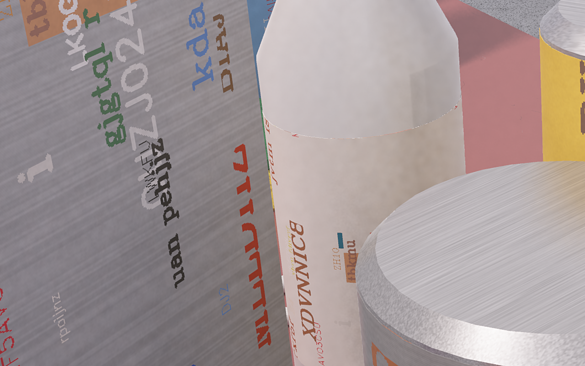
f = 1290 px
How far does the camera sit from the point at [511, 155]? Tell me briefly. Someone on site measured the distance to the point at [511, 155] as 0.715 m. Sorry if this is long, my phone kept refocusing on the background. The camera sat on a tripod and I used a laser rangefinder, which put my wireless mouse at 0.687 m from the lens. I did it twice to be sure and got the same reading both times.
The distance from the camera to the point at [511, 155] is 0.715 m.
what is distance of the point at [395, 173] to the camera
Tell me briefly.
The z-distance from the camera to the point at [395, 173] is 0.454 m.
